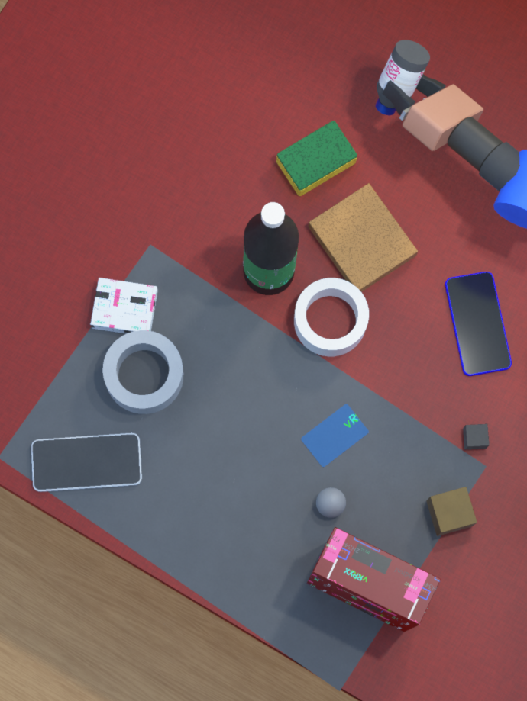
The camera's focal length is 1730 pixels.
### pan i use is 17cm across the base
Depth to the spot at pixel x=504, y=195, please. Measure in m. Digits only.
2.34

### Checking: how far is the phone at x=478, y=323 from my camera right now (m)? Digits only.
2.54

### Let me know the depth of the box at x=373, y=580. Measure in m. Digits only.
2.26

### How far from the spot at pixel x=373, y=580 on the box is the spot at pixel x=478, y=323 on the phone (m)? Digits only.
0.47

